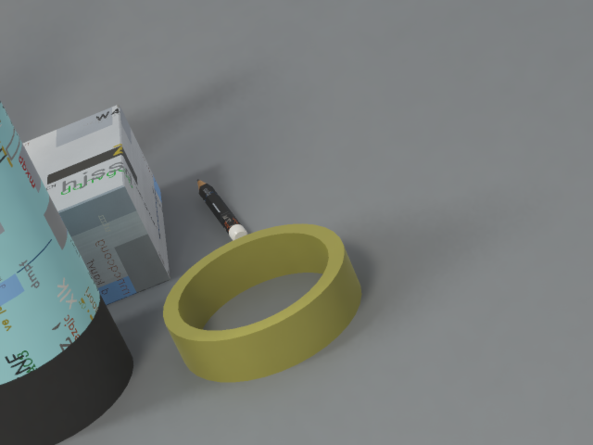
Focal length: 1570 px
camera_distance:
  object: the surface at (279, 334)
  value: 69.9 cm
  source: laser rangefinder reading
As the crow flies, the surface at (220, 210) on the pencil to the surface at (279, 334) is 16.1 cm.
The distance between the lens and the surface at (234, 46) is 106.5 cm.
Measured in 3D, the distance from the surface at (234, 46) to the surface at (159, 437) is 42.5 cm.
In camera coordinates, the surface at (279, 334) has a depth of 69.9 cm.
